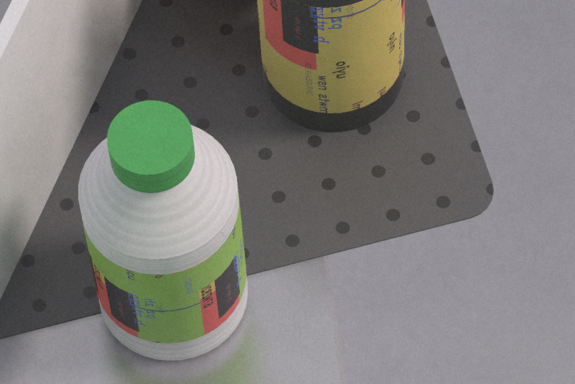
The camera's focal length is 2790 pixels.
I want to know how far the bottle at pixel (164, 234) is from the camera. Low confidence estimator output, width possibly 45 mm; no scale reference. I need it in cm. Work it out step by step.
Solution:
Physical size ≈ 5.6 cm
Endpoints: (87, 244), (240, 216)
Size in the image = sqrt((240 - 87)^2 + (244 - 216)^2) = 156 px
Depth = focal length * physical size / size in the image = 2790 * 5.6 / 156 = 100.2 cm
